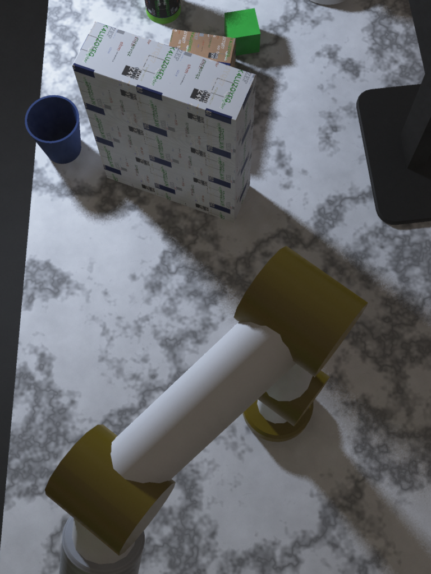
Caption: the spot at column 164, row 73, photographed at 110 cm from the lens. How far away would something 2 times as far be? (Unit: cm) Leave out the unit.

220

